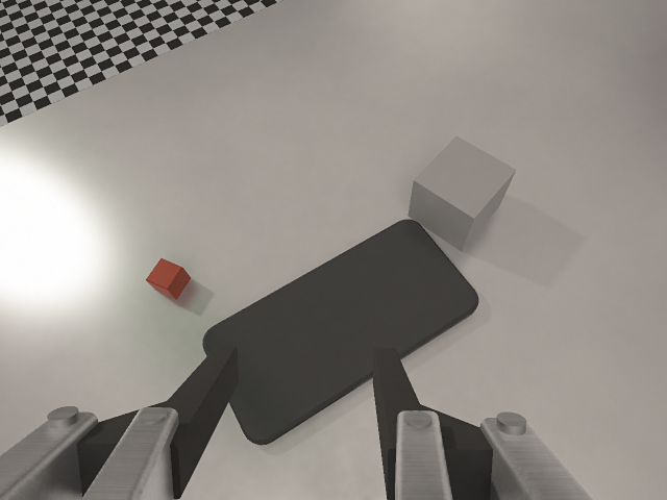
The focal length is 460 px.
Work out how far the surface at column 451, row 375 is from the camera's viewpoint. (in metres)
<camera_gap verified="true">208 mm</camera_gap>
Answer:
That's 0.208 meters.
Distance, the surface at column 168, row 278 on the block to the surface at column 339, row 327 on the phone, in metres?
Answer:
I get 0.086 meters.
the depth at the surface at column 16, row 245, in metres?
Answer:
The camera is 0.254 meters from the surface at column 16, row 245.
